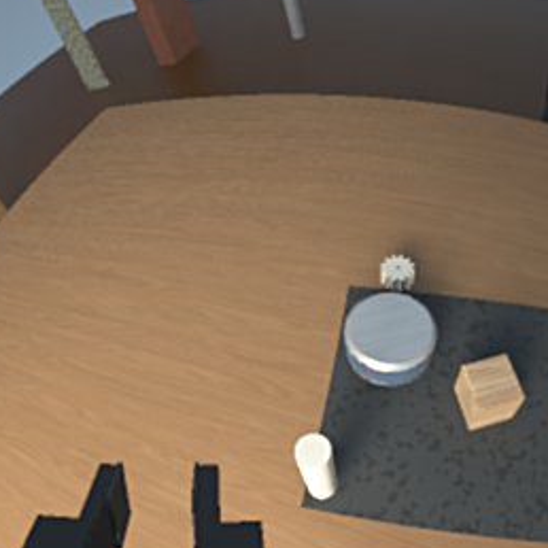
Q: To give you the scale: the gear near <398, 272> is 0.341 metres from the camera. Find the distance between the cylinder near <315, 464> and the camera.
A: The camera is 0.203 metres from the cylinder near <315, 464>.
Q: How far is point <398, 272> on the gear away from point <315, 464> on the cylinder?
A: I get 0.183 metres.
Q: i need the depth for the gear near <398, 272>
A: I'll go with the given 0.341 metres.
